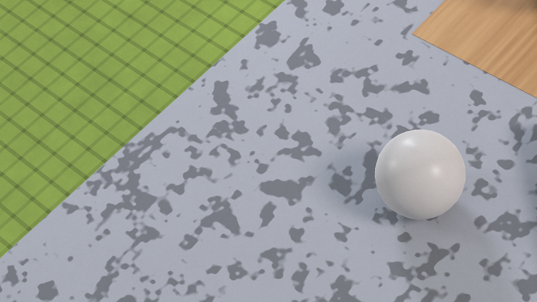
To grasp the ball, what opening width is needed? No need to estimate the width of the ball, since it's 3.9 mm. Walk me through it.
3.9 mm can't be right, so I'll go by the picture.
Distance ~ 51.2 cm
Opposite edges: (374, 174), (465, 174)
Span in pixels = 465 - 374 = 91 px
Focal length ~ 1180 px
Physical span = distance * span in pixels / focal length = 51.2 * 91 / 1180 = 3.9 cm
